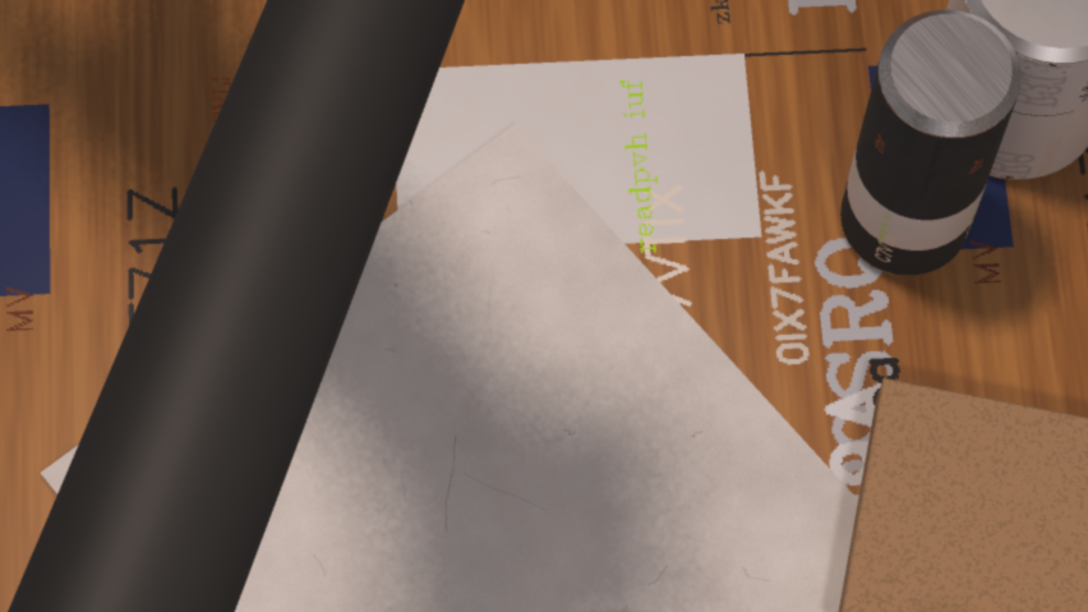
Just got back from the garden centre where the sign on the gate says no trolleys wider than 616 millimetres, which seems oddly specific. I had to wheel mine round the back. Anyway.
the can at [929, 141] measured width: 51 millimetres
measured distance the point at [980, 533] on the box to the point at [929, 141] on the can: 157 millimetres
